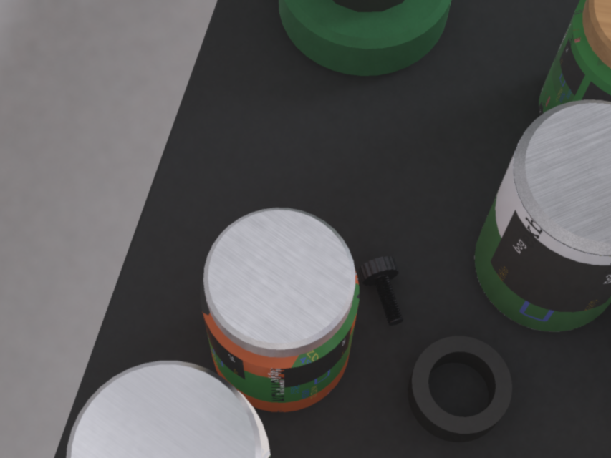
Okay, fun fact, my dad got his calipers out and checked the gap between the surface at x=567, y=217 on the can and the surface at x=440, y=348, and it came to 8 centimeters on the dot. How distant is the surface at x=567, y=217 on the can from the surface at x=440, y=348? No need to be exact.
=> 8 centimeters.
